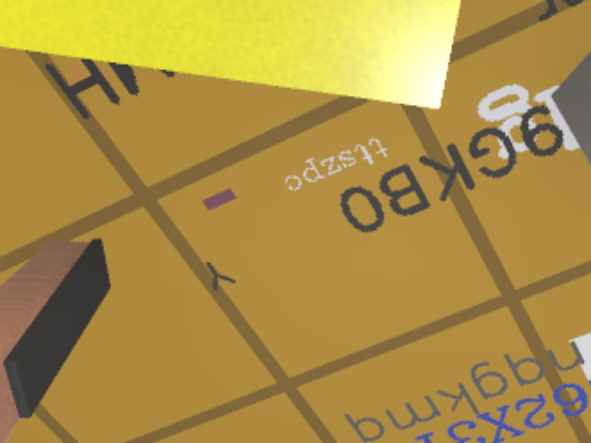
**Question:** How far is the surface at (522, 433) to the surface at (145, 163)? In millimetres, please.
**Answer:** approximately 89 millimeters

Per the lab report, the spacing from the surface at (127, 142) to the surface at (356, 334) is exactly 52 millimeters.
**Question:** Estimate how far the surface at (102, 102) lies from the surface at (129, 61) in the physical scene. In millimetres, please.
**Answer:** approximately 28 millimeters

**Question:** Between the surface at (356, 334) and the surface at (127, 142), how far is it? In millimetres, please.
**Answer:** 52 millimeters

